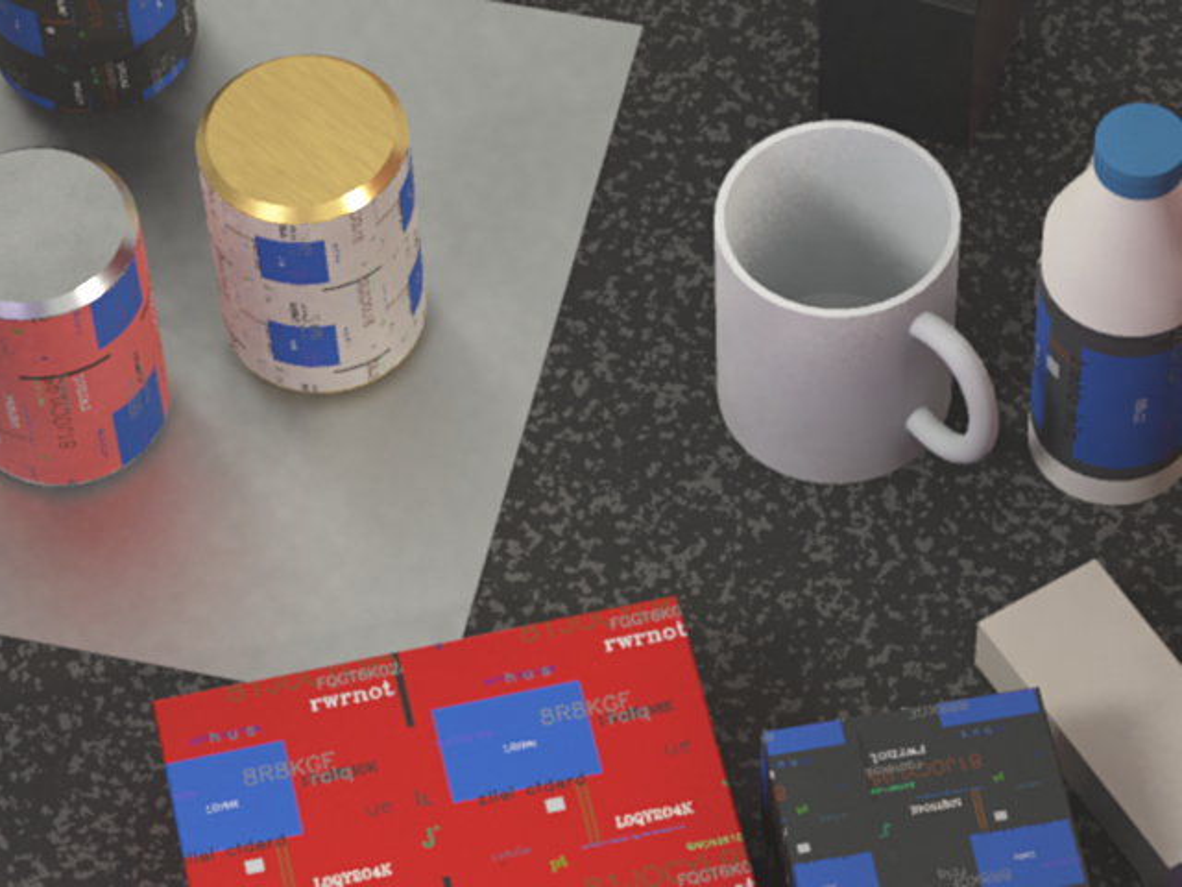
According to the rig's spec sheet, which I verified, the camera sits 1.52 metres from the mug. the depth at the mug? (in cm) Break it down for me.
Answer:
Distance ≈ 152.0 cm (from the question)
No estimate is needed, so the answer is 152.0 cm.
